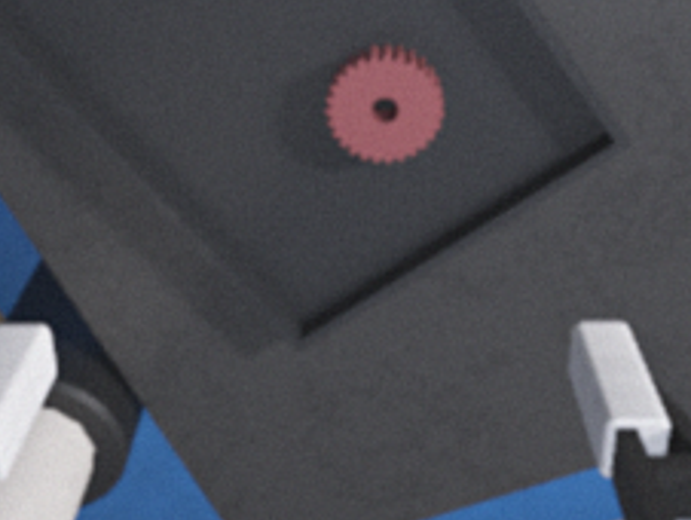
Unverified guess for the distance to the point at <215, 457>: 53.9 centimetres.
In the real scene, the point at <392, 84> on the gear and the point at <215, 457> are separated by 23.9 centimetres, point to point.
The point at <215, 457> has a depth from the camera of 52.6 centimetres.
